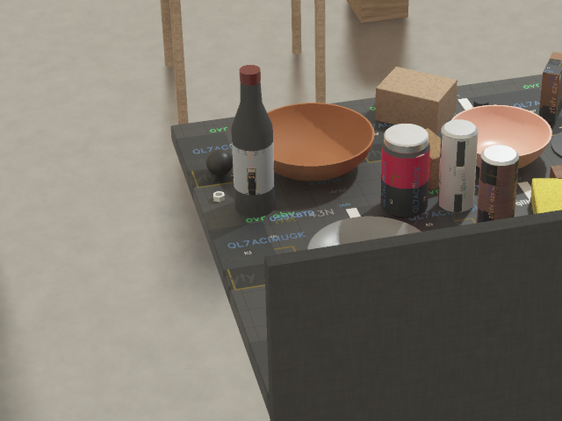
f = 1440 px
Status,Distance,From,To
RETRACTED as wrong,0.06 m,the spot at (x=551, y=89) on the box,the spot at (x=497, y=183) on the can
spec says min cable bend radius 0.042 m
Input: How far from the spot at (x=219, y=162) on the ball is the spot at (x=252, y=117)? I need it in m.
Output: 0.17
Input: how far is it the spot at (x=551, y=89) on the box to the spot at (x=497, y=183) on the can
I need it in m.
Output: 0.37
